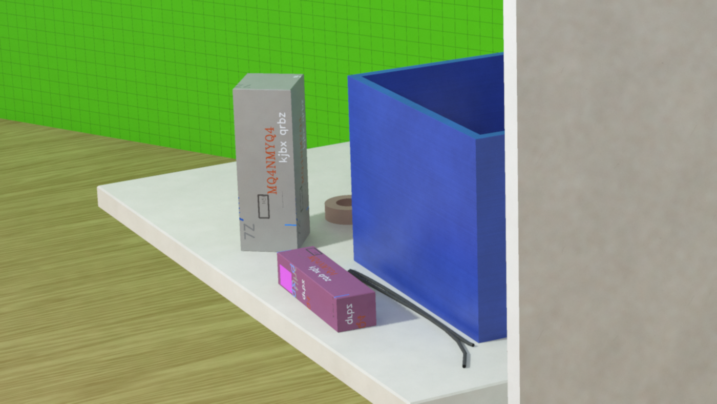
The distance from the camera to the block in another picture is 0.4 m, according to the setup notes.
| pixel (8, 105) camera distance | 6.1 m |
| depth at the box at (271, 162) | 2.5 m |
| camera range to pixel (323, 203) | 2.7 m |
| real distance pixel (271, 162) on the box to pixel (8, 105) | 3.6 m |
